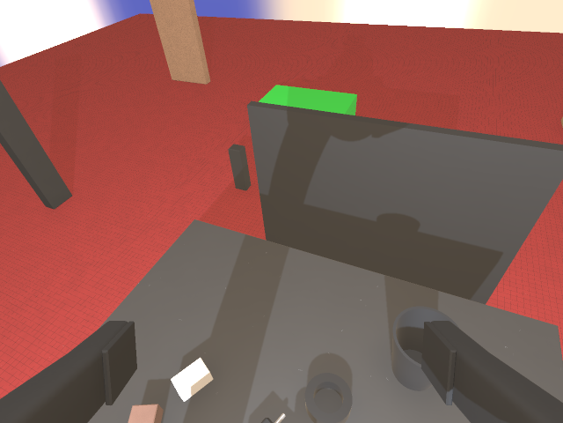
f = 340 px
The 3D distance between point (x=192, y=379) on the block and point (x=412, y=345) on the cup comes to 10.4 in.
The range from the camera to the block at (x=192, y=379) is 15.4 in.
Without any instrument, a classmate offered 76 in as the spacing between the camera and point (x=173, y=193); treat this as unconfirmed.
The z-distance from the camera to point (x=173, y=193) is 76.2 in.
